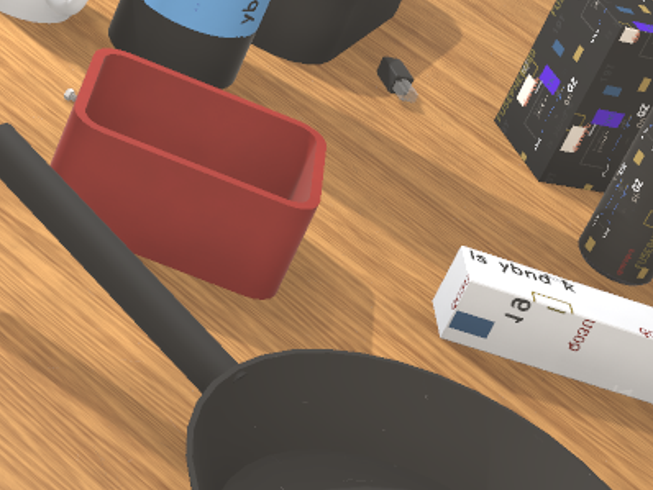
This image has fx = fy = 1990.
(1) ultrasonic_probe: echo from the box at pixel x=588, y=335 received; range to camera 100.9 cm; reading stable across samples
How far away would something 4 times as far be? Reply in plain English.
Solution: That would be 403.6 cm.
